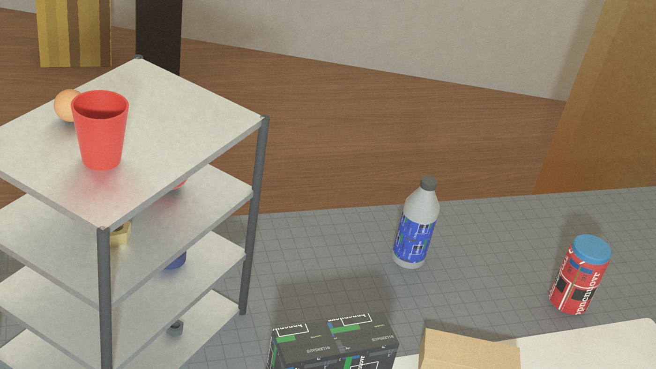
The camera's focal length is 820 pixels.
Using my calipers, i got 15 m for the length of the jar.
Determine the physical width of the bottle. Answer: about 6.3 cm
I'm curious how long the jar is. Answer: I think there's been a mix-up: it looks like 15.4 cm, not 15 m.
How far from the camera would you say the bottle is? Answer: about 149 cm
